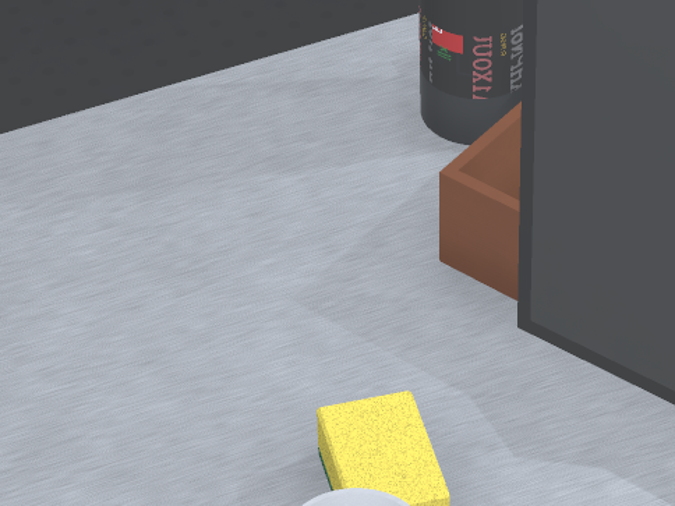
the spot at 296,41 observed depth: 3.47 m
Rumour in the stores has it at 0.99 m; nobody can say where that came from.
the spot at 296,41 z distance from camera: 3.47 m
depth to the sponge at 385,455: 1.84 m
